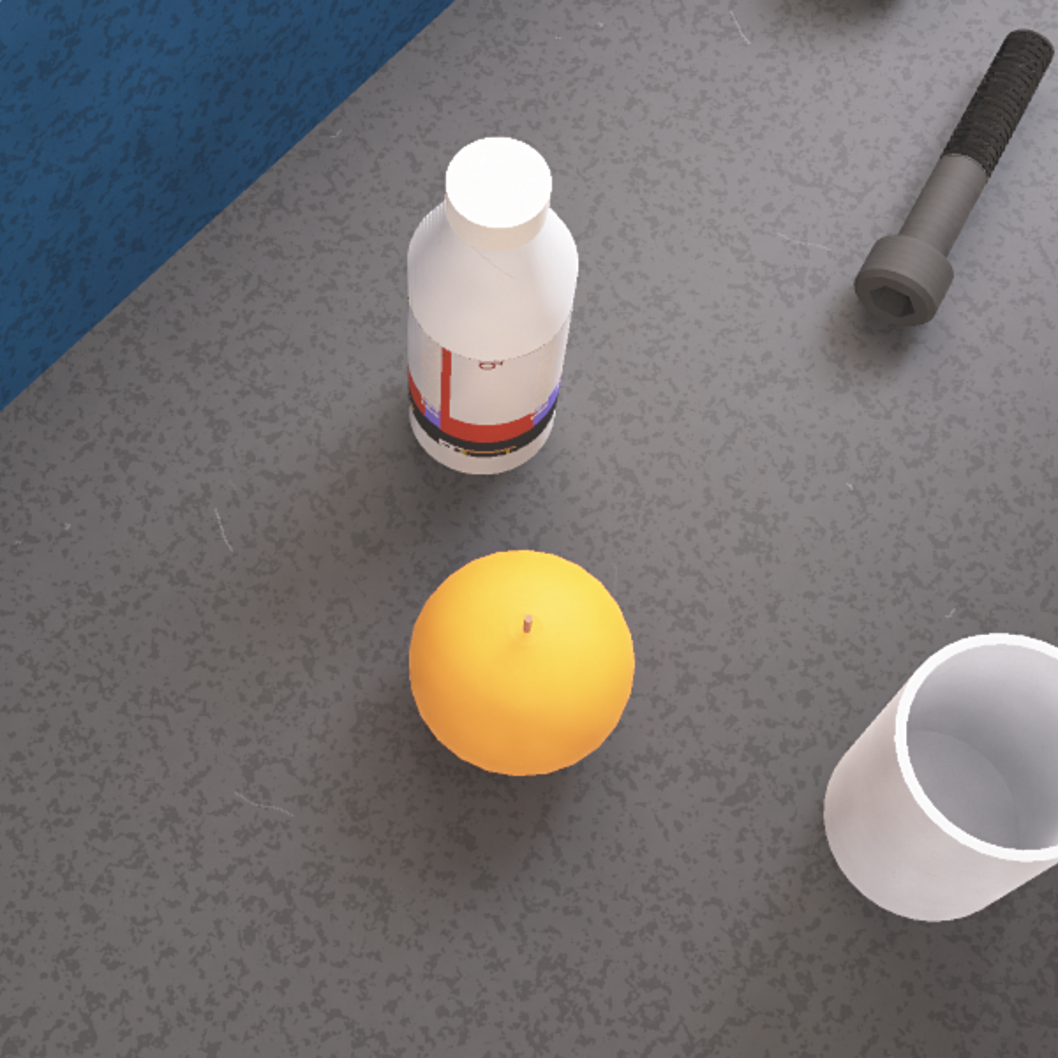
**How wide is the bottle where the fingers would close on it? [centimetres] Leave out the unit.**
5

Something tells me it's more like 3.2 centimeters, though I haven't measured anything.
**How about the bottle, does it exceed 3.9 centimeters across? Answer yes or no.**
Yes

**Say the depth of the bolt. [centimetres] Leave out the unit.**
64.6

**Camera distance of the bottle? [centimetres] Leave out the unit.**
53.2

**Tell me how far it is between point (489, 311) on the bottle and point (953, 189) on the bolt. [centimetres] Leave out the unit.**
21.6

